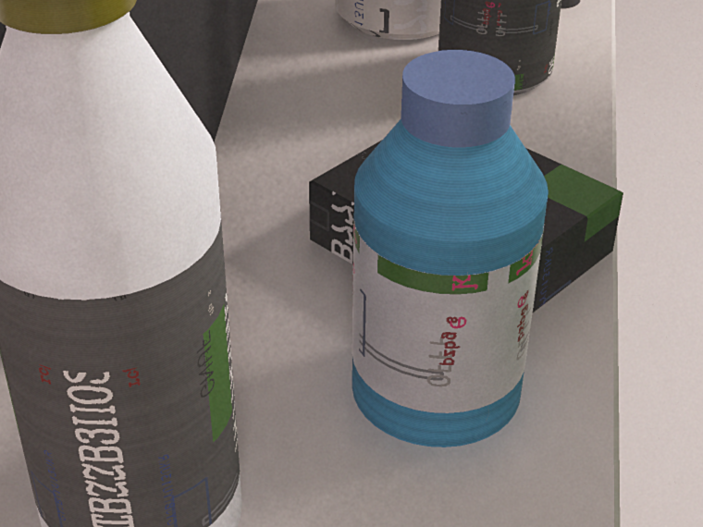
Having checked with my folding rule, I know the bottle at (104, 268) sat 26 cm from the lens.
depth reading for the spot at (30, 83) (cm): 24.8
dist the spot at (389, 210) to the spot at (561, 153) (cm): 19.7
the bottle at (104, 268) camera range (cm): 26
